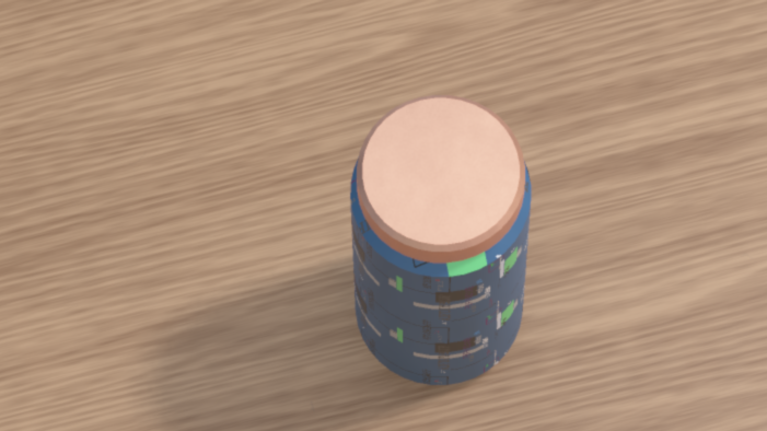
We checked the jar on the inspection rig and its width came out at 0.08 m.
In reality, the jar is 0.08 m wide.
